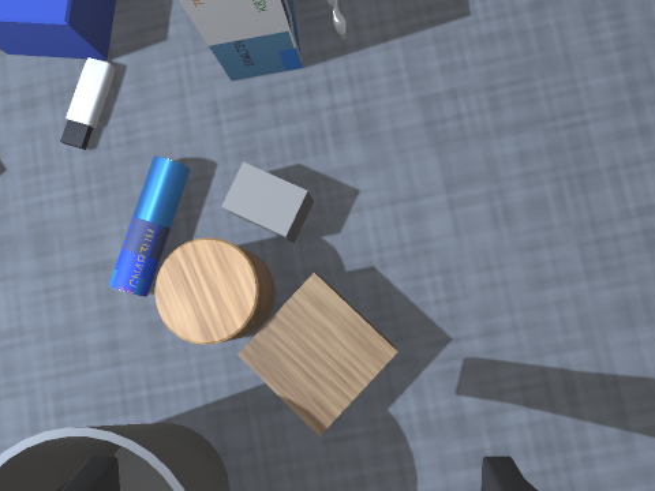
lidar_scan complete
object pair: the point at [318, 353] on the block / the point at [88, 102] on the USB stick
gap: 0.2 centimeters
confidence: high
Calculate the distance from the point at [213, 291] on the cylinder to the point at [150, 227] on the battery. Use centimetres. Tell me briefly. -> That's roughly 5.2 centimeters.
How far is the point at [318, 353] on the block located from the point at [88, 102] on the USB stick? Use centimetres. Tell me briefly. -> That 0.2 centimeters doesn't fit this picture. I'd estimate 17.1 centimeters.
